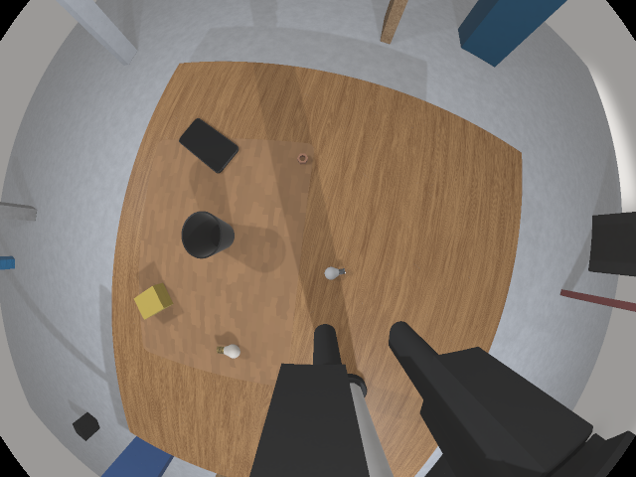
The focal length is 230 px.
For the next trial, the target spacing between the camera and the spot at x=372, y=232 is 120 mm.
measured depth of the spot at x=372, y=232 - 456 mm
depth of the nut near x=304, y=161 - 443 mm
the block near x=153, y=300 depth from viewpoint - 401 mm
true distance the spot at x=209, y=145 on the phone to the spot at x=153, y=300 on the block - 357 mm
